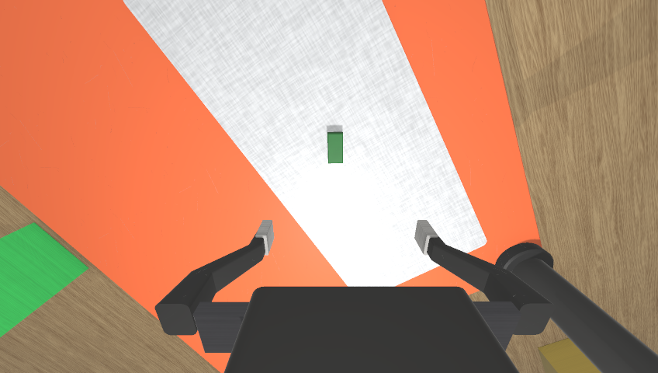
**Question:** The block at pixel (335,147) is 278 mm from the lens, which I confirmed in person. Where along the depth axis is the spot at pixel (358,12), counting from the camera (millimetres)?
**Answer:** 237 millimeters

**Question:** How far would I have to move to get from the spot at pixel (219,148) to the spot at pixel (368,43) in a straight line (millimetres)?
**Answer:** 203 millimeters

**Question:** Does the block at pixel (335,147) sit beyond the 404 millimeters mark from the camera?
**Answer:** no

